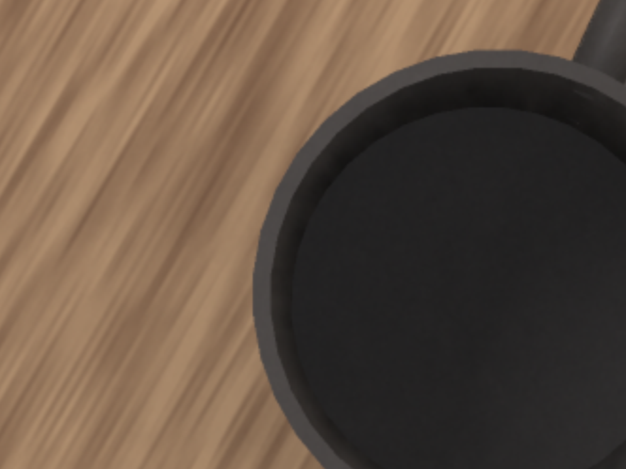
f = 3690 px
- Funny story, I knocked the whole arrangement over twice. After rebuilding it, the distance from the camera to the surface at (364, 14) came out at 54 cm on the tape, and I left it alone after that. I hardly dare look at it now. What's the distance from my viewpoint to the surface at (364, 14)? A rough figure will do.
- 54 cm
